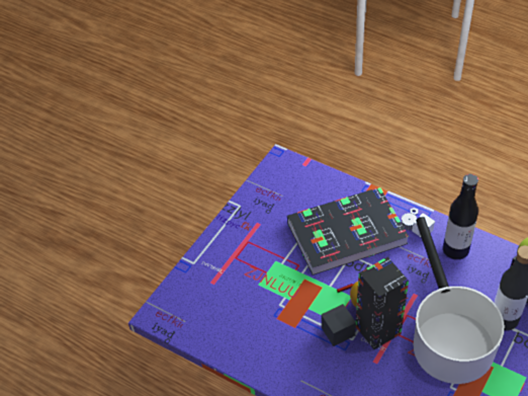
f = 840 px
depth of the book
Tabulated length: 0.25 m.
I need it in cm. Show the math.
Real size ≈ 25.0 cm (as stated)
Edges: (299, 245), (395, 214)
Size in pixels = √((395 - 299)² + (245 - 214)²) = 101 px
Depth = focal length × real size / size in pixels = 840 × 25.0 / 101 = 207.9 cm
